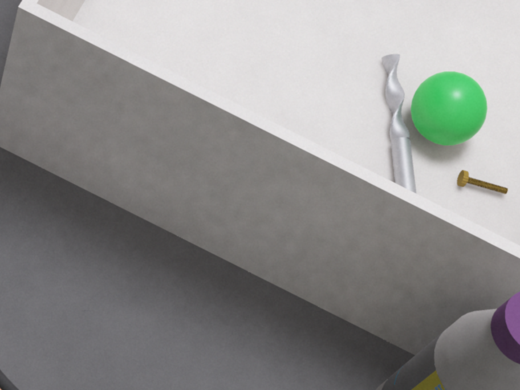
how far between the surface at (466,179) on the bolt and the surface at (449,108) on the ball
45 mm
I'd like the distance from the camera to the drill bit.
710 mm
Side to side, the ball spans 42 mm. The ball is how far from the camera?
684 mm
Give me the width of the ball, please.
42 mm
